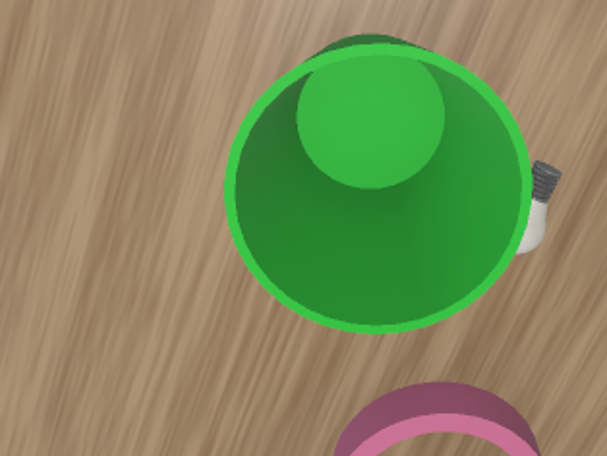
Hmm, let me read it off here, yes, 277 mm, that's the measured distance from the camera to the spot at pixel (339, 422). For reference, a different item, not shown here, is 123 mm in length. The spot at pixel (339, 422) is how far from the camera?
277 mm
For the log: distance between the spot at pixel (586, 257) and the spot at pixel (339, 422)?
92 mm
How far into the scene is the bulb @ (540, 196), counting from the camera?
234 mm
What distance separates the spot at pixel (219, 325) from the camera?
266 mm
